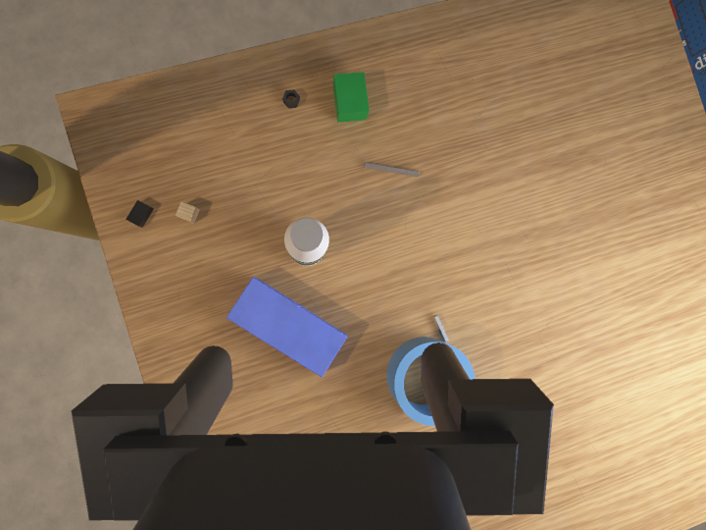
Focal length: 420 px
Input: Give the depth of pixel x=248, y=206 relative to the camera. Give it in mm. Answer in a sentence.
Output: The depth is 522 millimetres.
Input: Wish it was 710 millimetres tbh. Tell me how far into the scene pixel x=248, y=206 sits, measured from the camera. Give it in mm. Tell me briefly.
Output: Around 522 millimetres.
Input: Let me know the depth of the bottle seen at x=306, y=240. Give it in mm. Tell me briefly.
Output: 385 millimetres from the camera.
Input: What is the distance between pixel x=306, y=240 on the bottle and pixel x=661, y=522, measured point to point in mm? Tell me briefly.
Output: 618 millimetres or so.
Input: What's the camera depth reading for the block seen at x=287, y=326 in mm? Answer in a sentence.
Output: It's 490 millimetres away.
